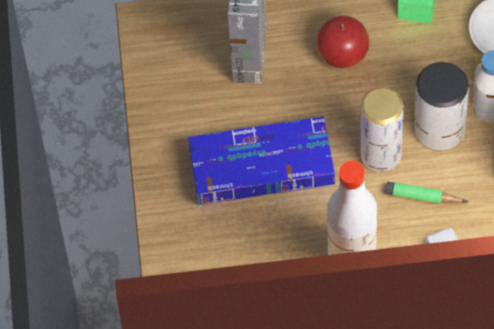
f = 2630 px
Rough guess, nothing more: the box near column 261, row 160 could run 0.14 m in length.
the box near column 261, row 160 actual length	0.18 m
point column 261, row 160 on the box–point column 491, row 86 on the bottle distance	0.31 m
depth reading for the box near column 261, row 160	3.34 m
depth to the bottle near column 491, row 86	3.33 m
